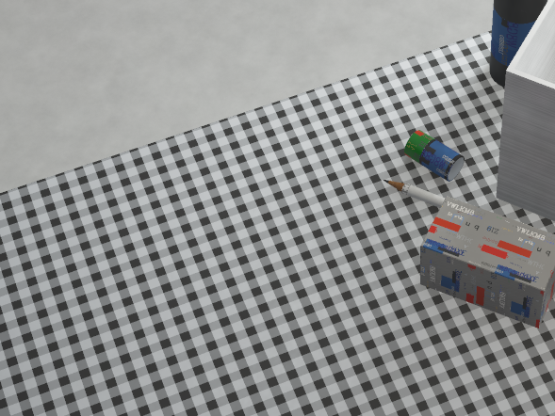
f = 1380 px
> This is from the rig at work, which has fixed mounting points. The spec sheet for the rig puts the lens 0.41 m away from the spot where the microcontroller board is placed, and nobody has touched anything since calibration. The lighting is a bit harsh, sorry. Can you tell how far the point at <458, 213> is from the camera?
Its depth is about 1.43 m.
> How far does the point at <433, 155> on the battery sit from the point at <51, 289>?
Roughly 0.44 m in a straight line.
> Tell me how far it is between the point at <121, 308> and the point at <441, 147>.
I get 0.39 m.
